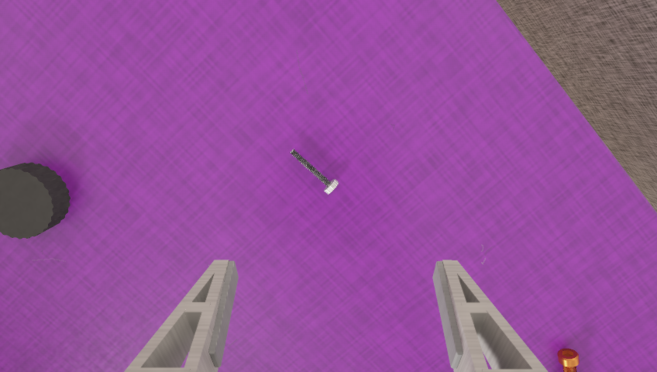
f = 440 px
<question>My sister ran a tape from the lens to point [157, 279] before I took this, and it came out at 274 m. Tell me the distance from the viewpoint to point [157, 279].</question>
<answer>About 274 mm, going by the photo. Is 274 m a typo?</answer>
